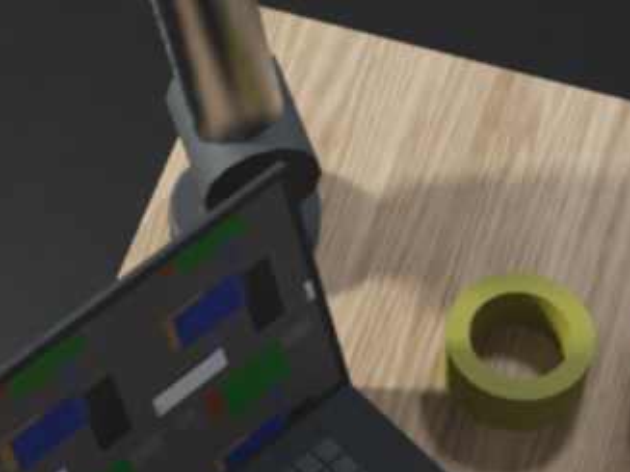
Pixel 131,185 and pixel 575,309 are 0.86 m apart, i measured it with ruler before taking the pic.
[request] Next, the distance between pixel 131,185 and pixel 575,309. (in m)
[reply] 0.86 m
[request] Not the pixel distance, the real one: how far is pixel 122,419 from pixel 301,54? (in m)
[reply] 0.4 m
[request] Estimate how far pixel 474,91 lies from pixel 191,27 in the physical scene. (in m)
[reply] 0.37 m
